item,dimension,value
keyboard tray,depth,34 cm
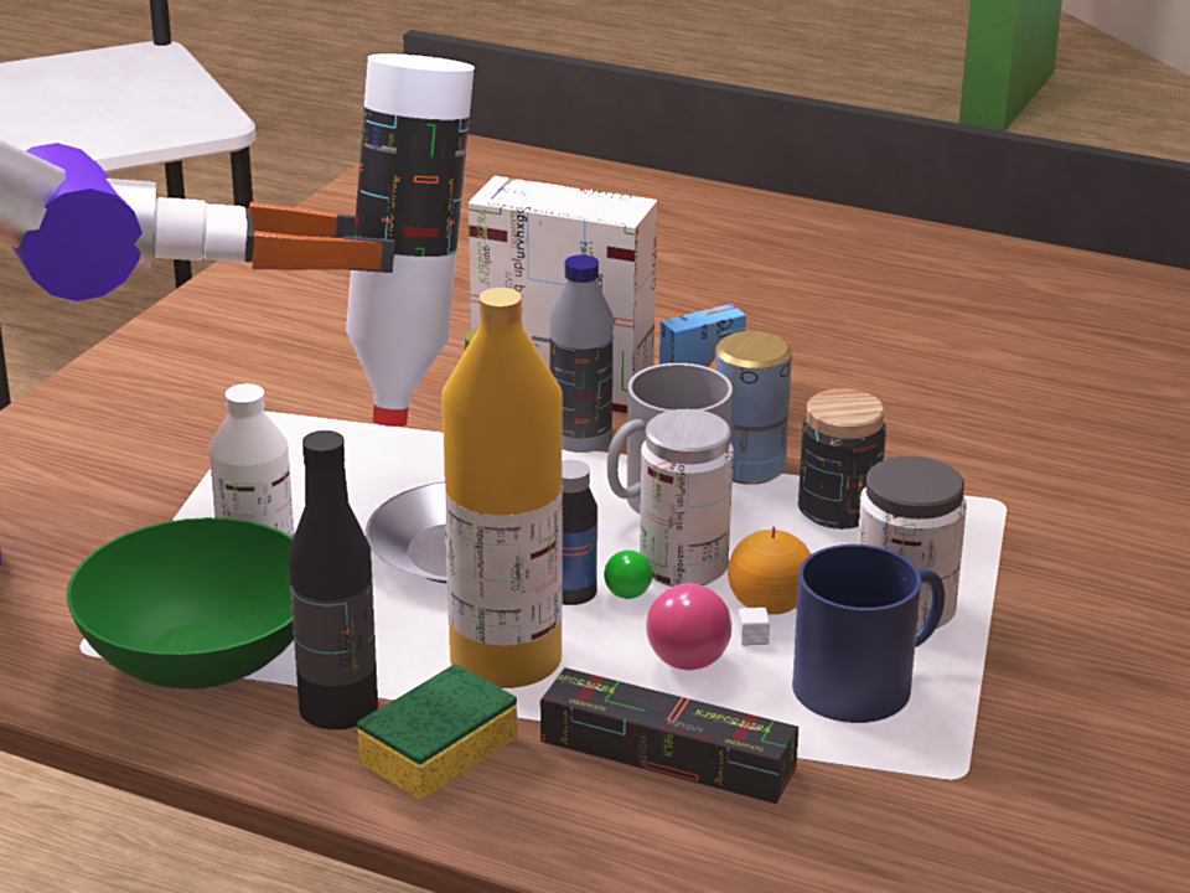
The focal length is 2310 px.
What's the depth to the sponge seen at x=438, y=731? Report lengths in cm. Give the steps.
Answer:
Physical size ≈ 7.5 cm
Opposite edges: (412, 688), (463, 772)
Size in pixels = √((463 − 412)² + (772 − 688)²) = 98 px
Depth = focal length × physical size / size in pixels = 2310 × 7.5 / 98 = 176.8 cm
